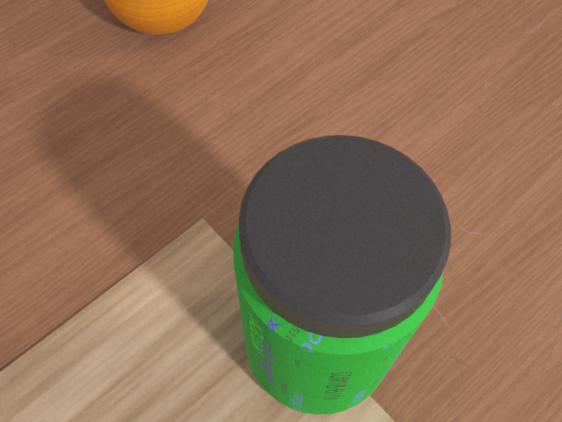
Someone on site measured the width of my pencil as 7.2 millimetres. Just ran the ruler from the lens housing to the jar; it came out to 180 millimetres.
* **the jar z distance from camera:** 180 millimetres
